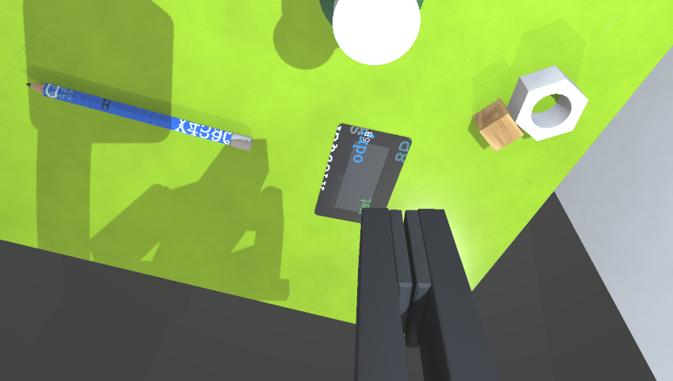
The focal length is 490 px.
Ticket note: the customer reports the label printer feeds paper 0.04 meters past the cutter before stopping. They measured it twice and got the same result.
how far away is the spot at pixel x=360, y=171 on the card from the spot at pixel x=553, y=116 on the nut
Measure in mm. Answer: As the crow flies, the spot at pixel x=553, y=116 on the nut to the spot at pixel x=360, y=171 on the card is 136 mm.
